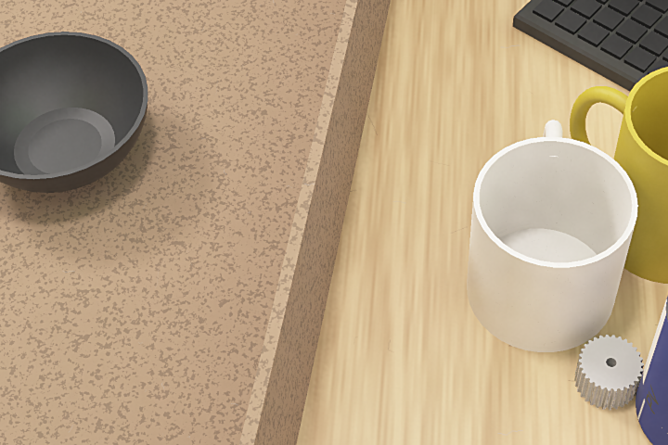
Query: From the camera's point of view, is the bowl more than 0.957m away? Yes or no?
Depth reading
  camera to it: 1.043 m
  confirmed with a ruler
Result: Yes
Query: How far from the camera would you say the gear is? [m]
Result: Approximately 0.873m
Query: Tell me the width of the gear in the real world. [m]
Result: Approximately 0.045m
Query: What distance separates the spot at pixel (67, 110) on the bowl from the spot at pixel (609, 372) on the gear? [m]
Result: Approximately 0.497m
